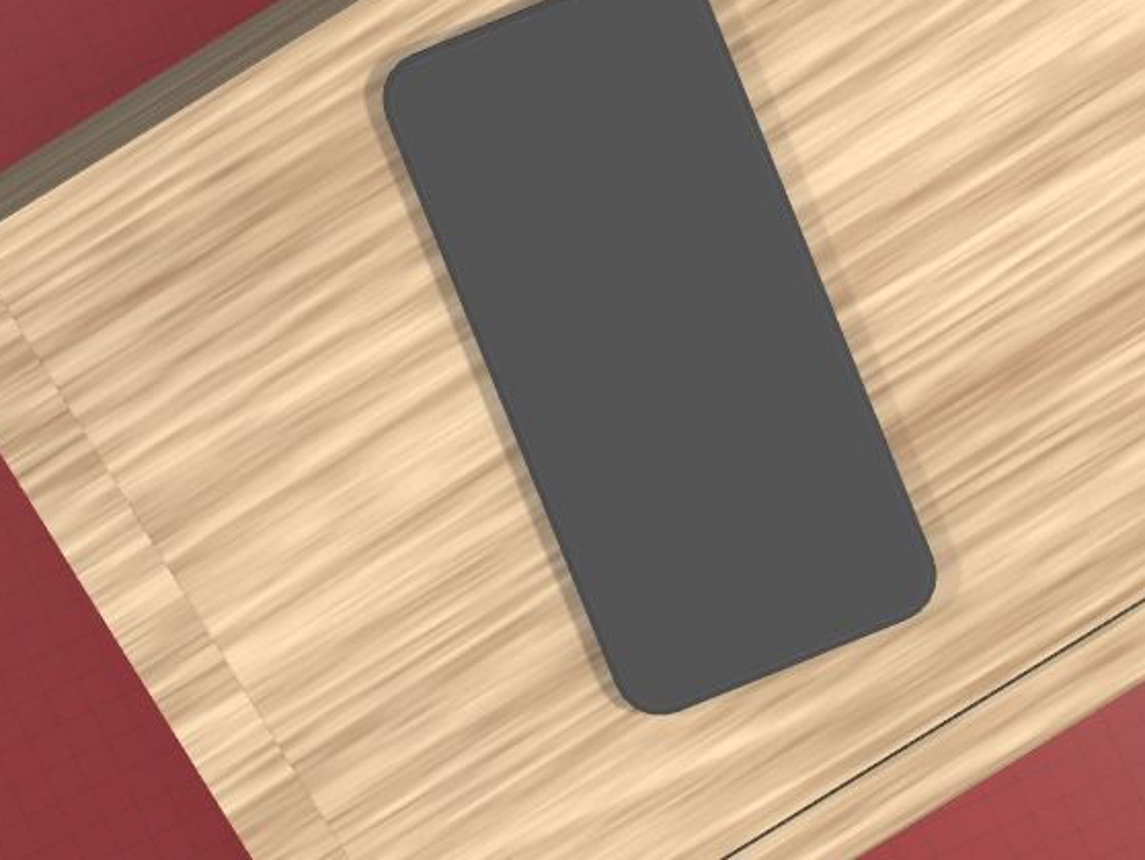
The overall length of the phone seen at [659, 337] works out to 0.15 m.
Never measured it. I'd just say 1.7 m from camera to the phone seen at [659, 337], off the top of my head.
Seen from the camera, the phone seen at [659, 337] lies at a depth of 1.61 m.
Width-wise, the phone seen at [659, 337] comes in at 0.07 m.
